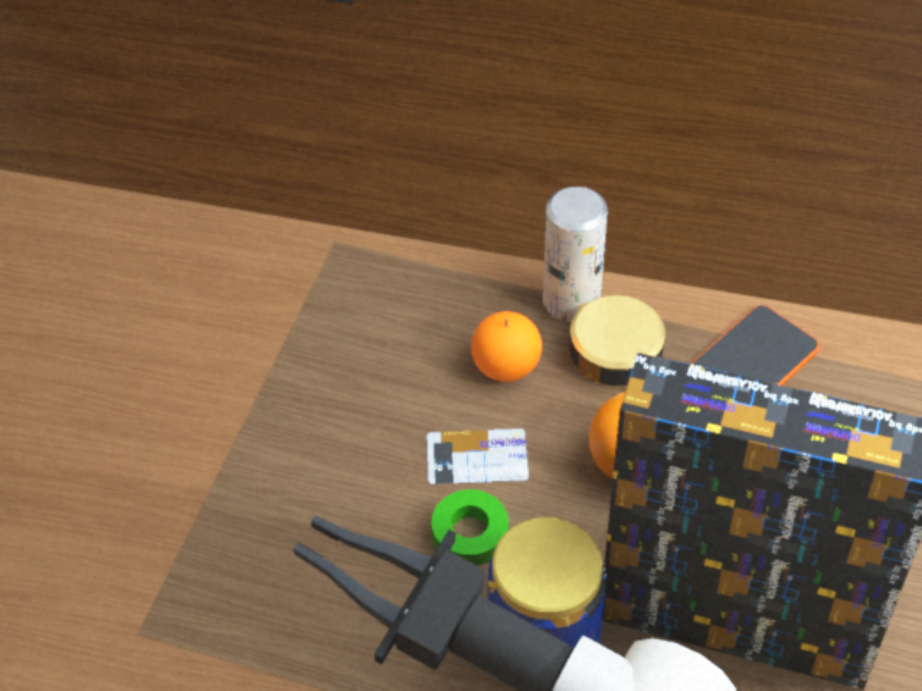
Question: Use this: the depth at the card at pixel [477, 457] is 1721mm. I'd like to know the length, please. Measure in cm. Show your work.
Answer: Distance from the camera = 172.1 cm (as stated)
Opposite edges: (428, 458), (524, 454)
Span in the image = √((524 − 428)² + (458 − 454)²) = 96 px
Focal length ≈ 1670 px
Actual span = distance from the camera × span in the image / focal length = 172.1 × 96 / 1670 = 9.9 cm
